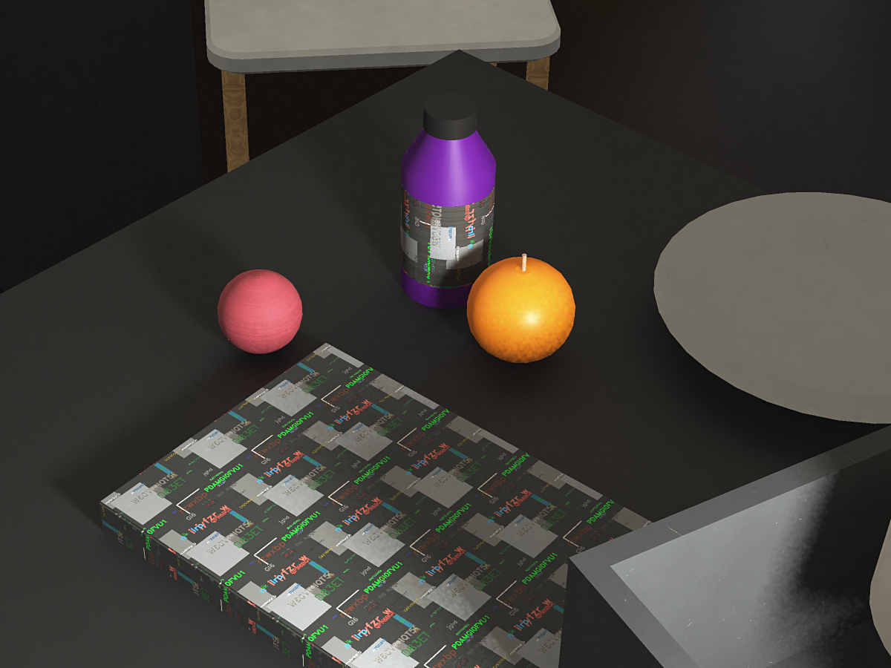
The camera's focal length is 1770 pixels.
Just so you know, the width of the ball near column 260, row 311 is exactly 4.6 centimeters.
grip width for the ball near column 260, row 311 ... 4.6 centimeters.
